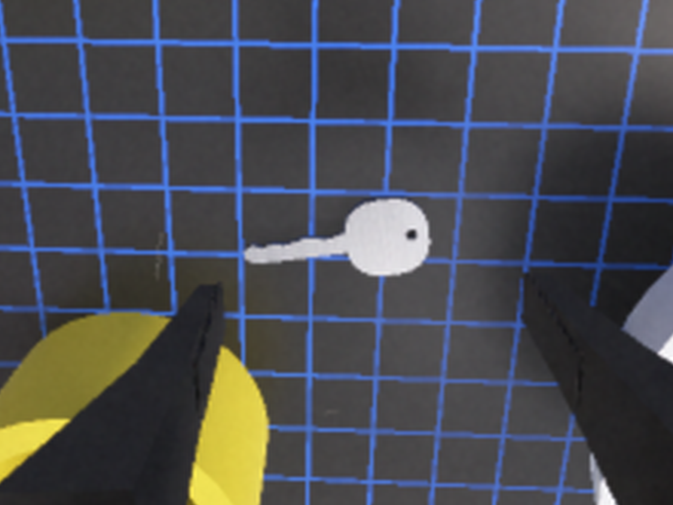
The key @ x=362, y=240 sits 191 mm from the camera.
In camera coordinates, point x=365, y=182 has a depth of 184 mm.
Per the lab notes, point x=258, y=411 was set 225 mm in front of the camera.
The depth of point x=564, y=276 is 208 mm.
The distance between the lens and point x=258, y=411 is 225 mm.
